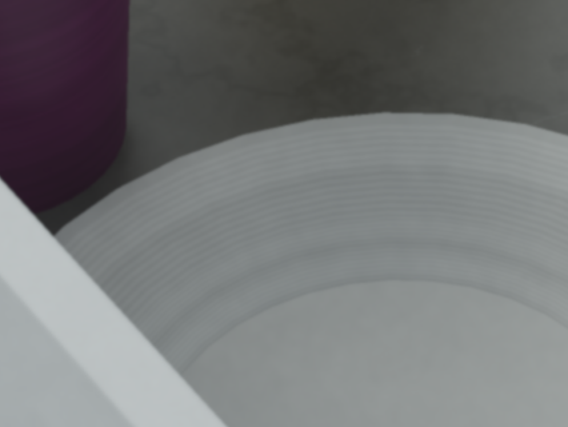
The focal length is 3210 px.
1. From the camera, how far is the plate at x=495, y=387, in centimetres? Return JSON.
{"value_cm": 59.2}
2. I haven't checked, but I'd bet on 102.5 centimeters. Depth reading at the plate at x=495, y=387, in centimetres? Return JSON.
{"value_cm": 59.2}
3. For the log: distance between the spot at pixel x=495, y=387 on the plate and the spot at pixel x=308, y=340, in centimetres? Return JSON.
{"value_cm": 3.7}
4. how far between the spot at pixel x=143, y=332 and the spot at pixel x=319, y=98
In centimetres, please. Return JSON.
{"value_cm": 8.1}
